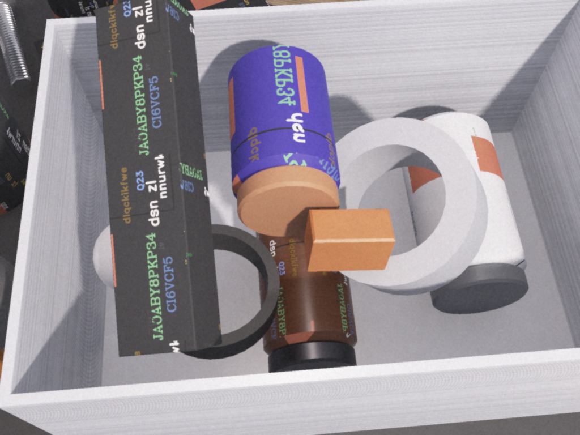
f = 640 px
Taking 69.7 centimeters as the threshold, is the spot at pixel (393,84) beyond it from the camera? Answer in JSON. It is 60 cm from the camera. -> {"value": false}
